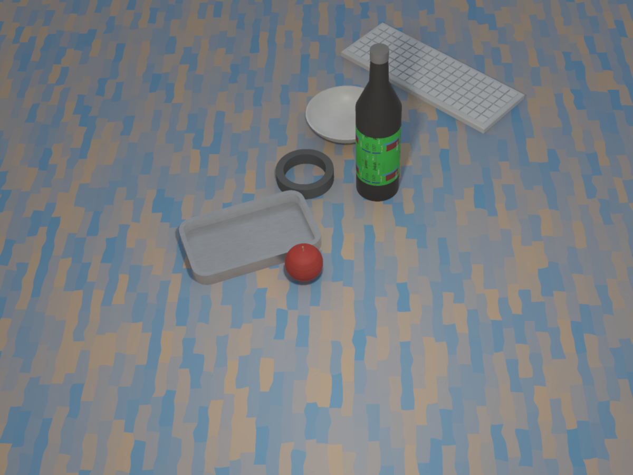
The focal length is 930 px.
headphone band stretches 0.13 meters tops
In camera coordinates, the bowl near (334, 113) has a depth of 1.77 meters.
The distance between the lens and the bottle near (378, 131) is 1.5 meters.
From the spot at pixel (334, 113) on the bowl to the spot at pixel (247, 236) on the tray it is 0.34 meters.
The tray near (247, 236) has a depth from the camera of 1.58 meters.
